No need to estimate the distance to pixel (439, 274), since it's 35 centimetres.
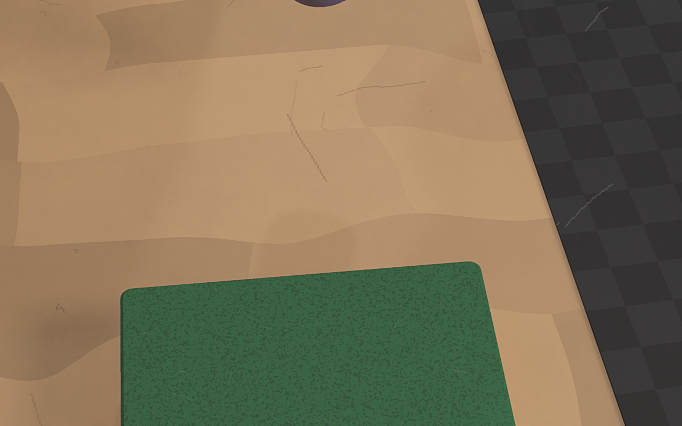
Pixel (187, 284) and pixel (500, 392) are 8.4 centimetres apart.
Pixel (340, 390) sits 32.7 centimetres from the camera.
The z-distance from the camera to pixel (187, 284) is 34.7 centimetres.
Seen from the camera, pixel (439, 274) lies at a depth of 35 centimetres.
